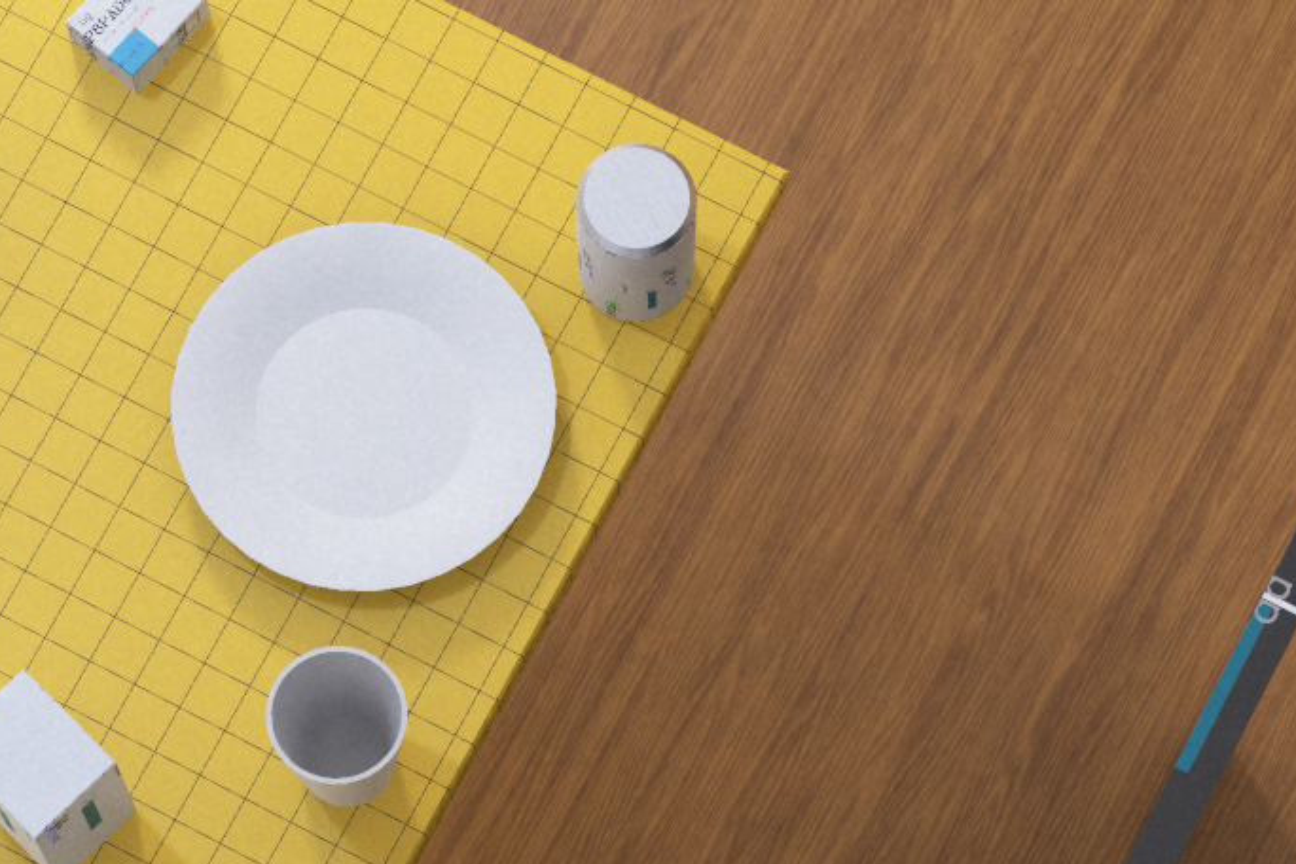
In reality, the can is 0.06 m wide.
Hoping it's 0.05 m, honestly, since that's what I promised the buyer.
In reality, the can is 0.06 m wide.
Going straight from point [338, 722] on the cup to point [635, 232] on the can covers 0.32 m.
